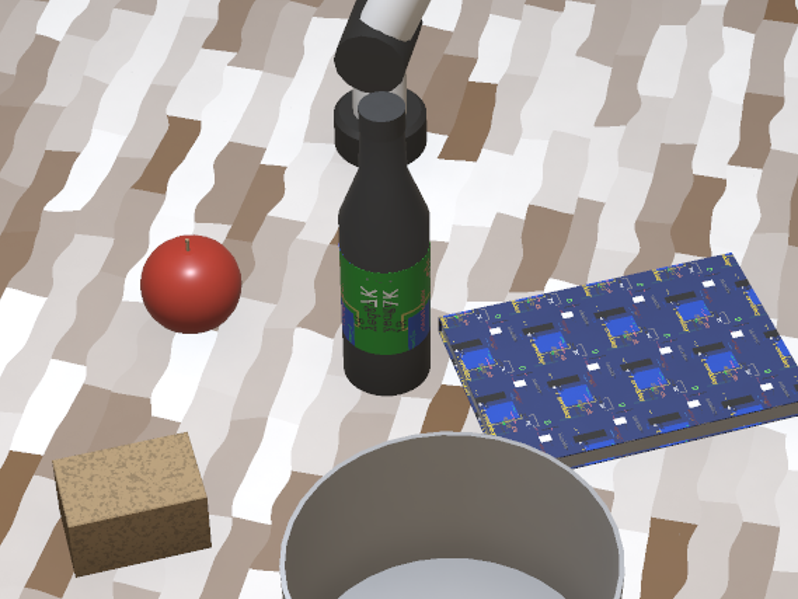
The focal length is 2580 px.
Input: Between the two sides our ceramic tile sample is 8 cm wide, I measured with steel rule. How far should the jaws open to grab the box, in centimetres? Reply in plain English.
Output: The span of the box from edge to edge is 9 cm.
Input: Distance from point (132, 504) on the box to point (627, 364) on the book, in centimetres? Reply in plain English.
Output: The direct distance between point (627, 364) on the book and point (132, 504) on the box works out to 36 cm.
